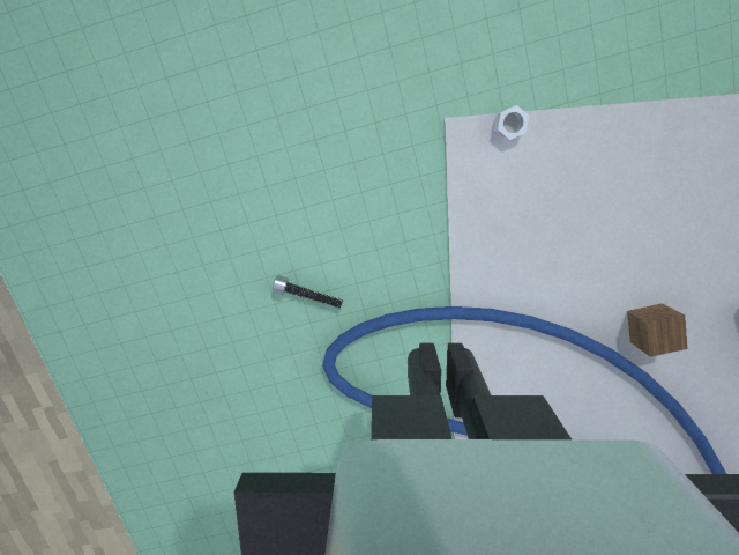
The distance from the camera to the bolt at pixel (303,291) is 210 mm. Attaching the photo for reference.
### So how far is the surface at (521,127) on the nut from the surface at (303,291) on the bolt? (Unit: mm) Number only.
118

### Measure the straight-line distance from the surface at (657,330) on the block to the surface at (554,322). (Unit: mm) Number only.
42

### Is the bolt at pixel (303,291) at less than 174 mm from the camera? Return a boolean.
false

